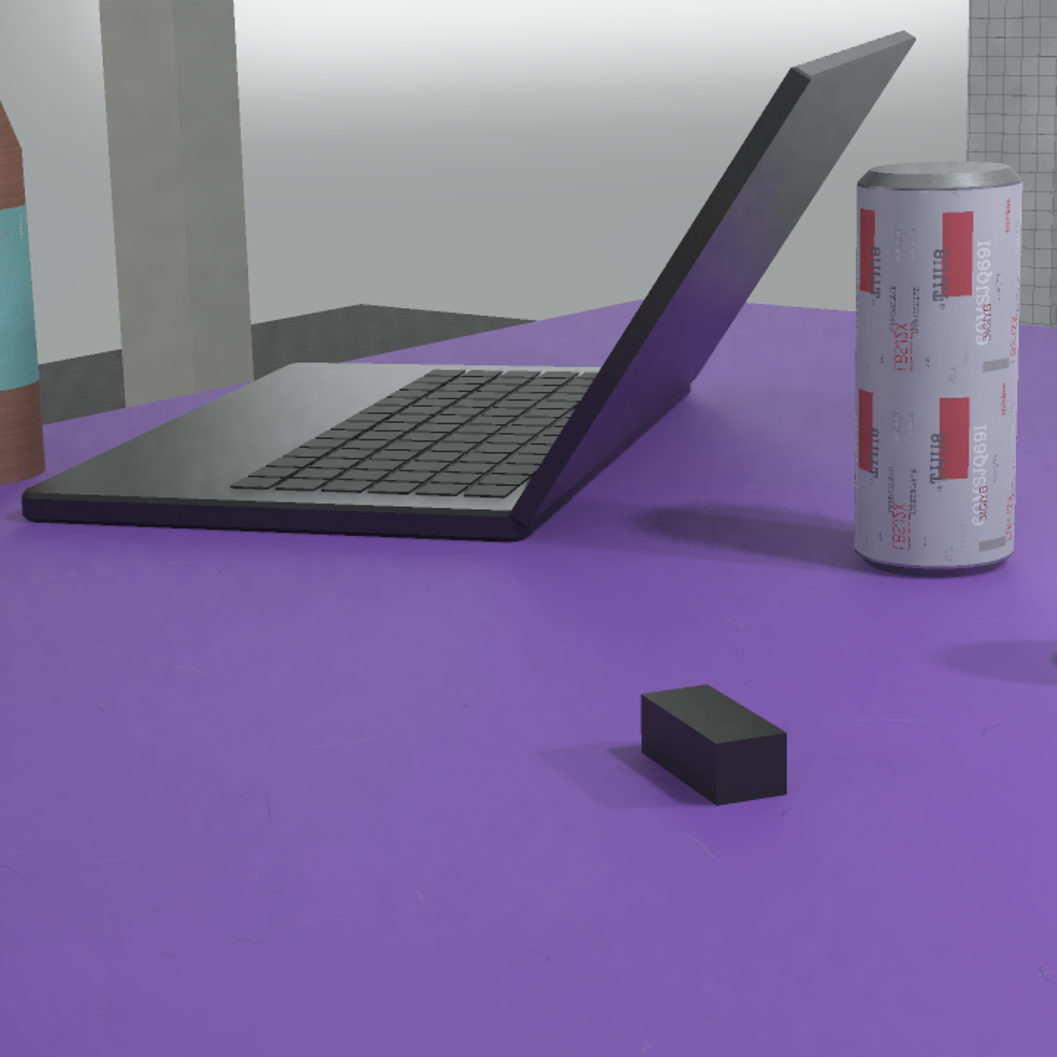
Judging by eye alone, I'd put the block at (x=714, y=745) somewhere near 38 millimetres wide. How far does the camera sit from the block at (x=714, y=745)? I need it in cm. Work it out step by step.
Real size ≈ 2.6 cm
Edge pixels: (688, 785), (738, 703)
Size in pixels = √((738 - 688)² + (785 - 703)²) = 96 px
Focal length ≈ 2350 px
Depth = focal length · real size / size in pixels = 2350 · 2.6 / 96 = 63.6 cm
